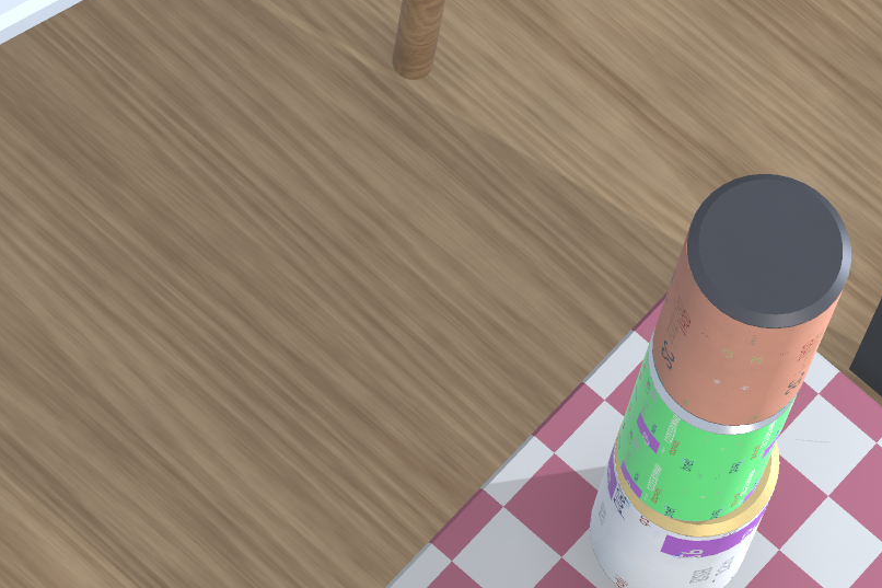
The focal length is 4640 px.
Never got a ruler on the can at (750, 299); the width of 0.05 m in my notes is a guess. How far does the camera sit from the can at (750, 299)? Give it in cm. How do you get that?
True size ≈ 6.4 cm
Edges: (675, 270), (824, 329)
Size in pixels = √((824 - 675)² + (329 - 270)²) = 160 px
Distance = focal length · true size / size in pixels = 4640 · 6.4 / 160 = 185.6 cm
